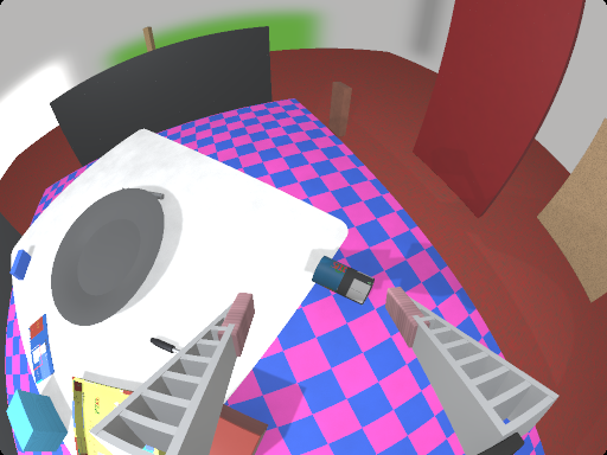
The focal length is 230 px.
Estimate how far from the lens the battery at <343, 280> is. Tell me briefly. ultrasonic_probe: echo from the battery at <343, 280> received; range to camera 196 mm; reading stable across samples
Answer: The z-distance from the camera to the battery at <343, 280> is 196 mm.
